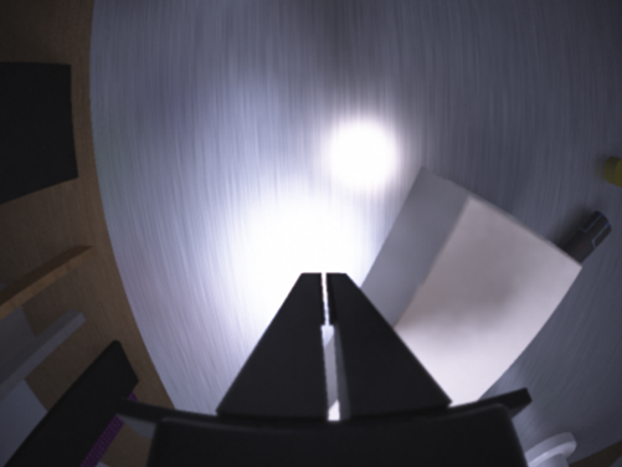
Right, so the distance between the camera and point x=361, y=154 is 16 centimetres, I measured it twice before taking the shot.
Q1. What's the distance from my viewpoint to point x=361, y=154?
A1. 16 centimetres

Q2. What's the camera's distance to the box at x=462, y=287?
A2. approximately 10 centimetres

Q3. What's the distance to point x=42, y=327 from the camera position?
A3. approximately 184 centimetres

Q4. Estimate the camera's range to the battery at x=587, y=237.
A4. approximately 14 centimetres

